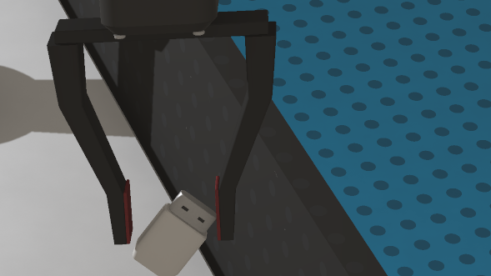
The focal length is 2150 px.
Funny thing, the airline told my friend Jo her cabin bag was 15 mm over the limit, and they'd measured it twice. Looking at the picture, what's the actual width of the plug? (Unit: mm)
around 24 mm
